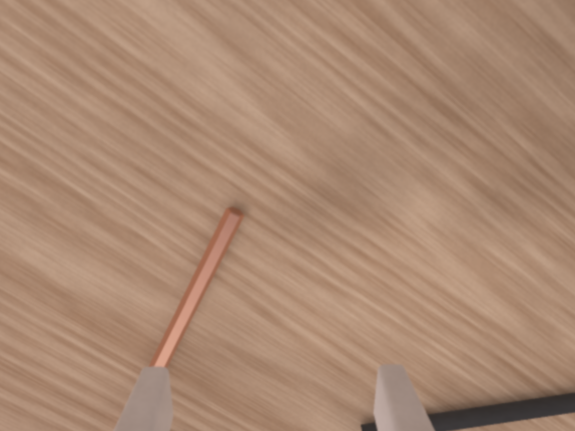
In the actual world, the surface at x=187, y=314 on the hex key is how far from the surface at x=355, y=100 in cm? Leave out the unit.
6.4

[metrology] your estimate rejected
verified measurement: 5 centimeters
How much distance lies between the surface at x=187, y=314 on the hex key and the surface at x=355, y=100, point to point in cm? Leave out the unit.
5

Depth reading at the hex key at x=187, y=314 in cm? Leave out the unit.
10.3

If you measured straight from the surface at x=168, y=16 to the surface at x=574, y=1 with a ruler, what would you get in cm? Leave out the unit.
6.3

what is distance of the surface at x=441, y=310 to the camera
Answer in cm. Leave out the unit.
10.8

